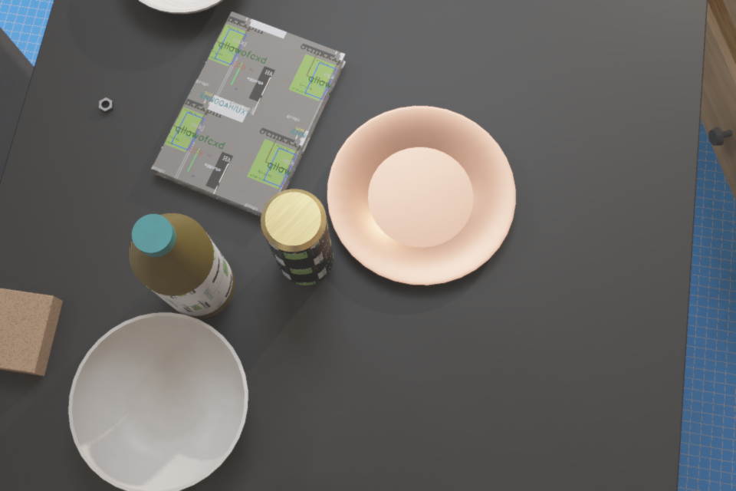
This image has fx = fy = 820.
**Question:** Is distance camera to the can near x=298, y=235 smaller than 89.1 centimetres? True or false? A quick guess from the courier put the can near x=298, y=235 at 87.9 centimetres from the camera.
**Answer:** true

